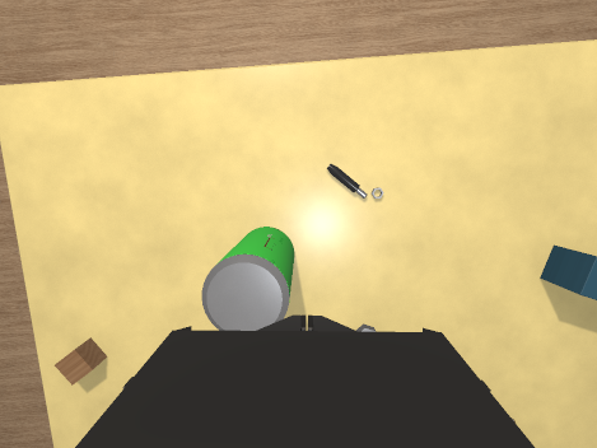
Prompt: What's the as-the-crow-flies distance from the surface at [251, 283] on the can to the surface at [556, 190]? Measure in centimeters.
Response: 30.7cm.

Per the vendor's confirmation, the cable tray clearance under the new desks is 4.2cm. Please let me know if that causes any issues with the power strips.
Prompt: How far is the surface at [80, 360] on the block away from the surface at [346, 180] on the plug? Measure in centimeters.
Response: 29.7cm.

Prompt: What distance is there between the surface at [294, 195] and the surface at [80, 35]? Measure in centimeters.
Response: 108.9cm.

